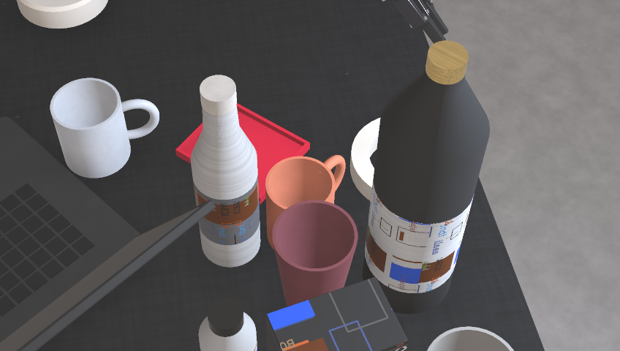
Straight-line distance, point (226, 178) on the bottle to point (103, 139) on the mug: 19.6 centimeters.
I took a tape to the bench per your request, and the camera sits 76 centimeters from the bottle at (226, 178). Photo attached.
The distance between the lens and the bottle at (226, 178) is 76 centimeters.
